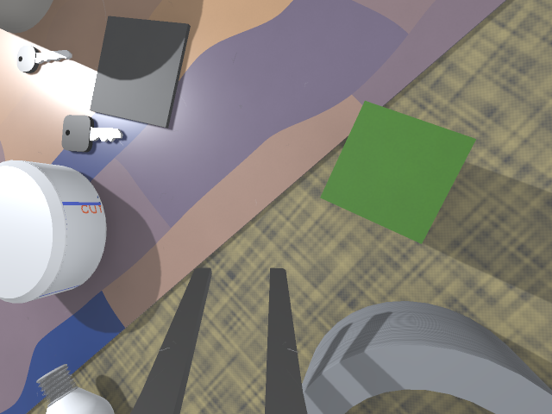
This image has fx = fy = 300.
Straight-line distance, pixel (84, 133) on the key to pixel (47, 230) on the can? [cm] 7 cm
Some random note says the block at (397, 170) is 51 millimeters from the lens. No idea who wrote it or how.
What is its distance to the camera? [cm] 10.8 cm
